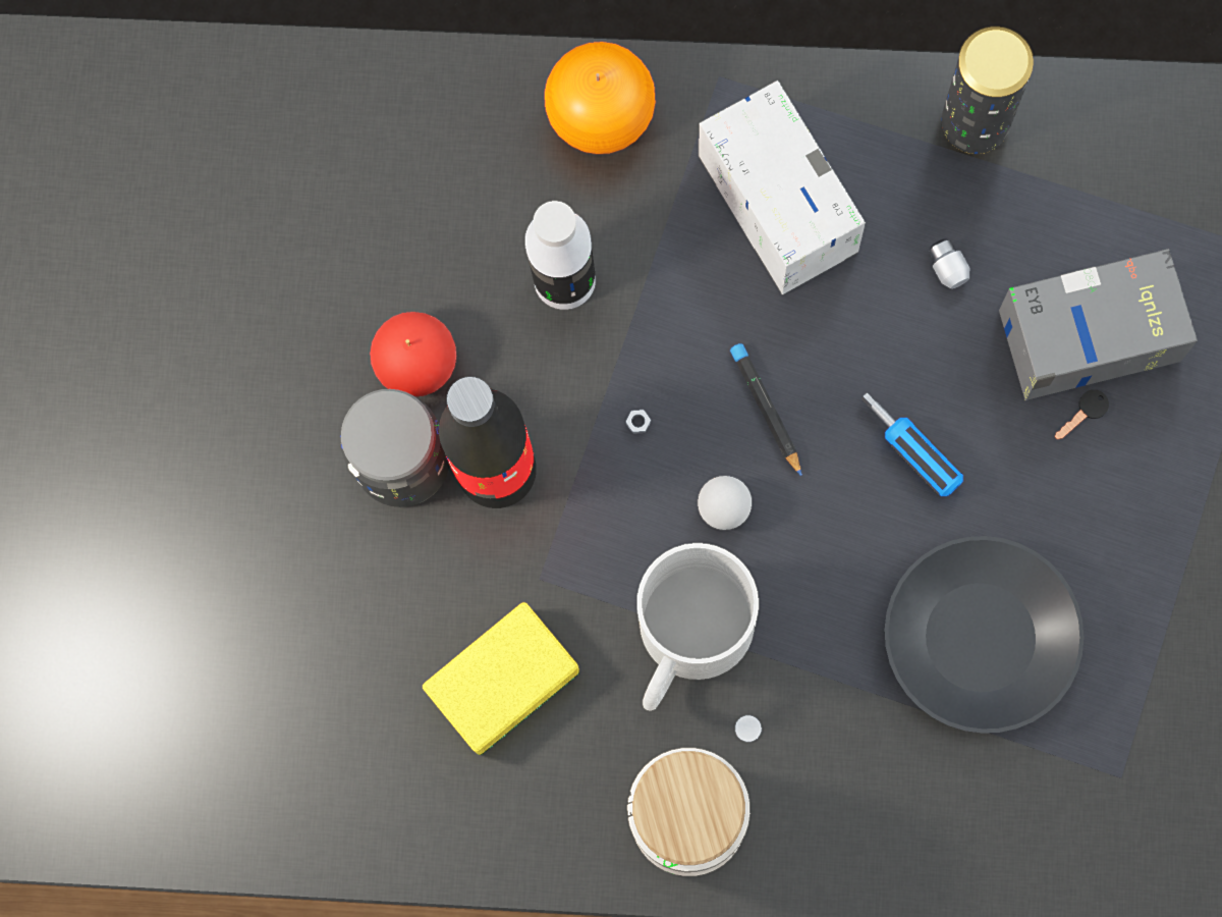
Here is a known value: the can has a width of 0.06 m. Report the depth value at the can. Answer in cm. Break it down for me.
Real size = 6.0 cm (given)
Endpoints: (952, 79), (1020, 101)
Size in pixels = sqrt((1020 - 952)^2 + (101 - 79)^2) = 71 px
Focal length: about 2420 px
Depth = focal length * real size / size in pixels = 2420 * 6.0 / 71 = 204.5 cm
